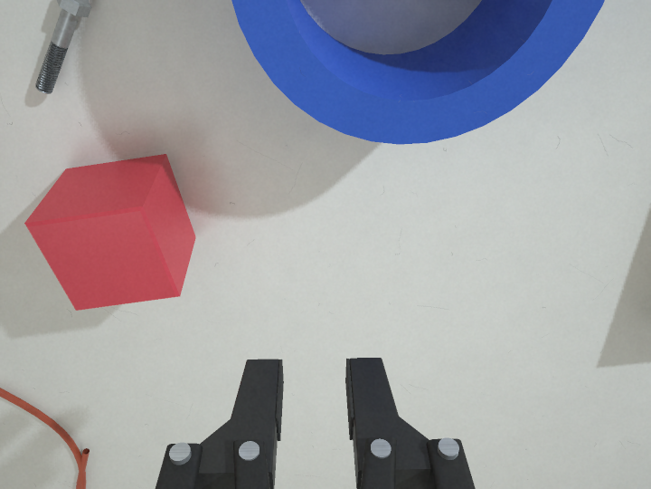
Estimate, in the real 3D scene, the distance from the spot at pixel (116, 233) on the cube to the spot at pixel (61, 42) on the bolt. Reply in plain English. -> My estimate is 69 millimetres.
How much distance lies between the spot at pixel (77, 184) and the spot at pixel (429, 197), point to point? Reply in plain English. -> Close to 149 millimetres.
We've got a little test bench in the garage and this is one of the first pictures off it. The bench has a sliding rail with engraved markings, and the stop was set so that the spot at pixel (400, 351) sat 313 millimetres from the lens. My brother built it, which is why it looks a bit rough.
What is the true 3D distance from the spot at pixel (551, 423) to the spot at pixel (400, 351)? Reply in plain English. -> 141 millimetres
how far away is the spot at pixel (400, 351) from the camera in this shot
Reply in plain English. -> From what you told me, 313 millimetres.
